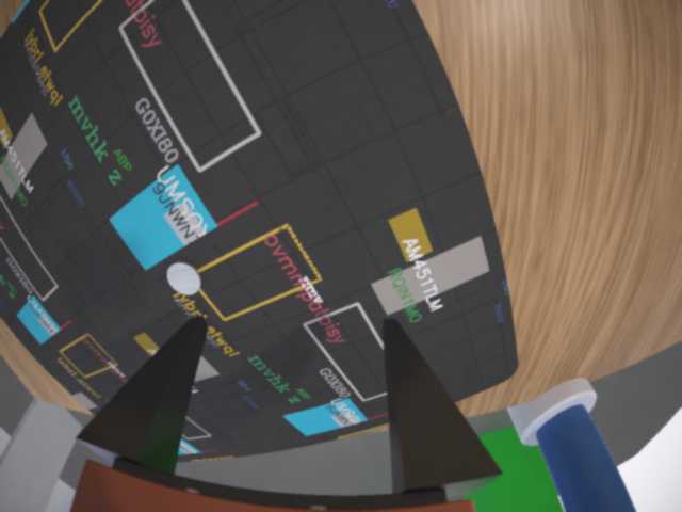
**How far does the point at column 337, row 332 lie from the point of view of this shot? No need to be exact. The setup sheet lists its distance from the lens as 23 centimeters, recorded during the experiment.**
23 centimeters.

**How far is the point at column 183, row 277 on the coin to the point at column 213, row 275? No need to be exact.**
2 centimeters.

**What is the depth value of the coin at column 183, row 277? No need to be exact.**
20 centimeters.

